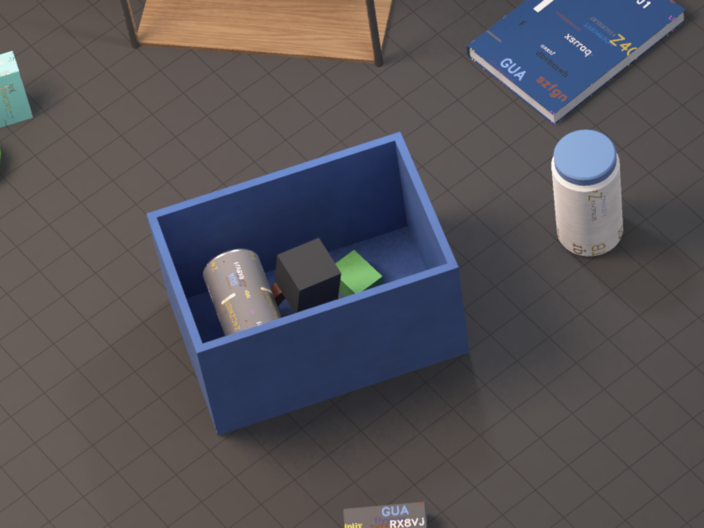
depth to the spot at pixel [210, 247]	3.62 meters
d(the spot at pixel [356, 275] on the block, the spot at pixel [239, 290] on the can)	0.17 meters
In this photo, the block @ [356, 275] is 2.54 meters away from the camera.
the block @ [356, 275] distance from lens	2.54 meters
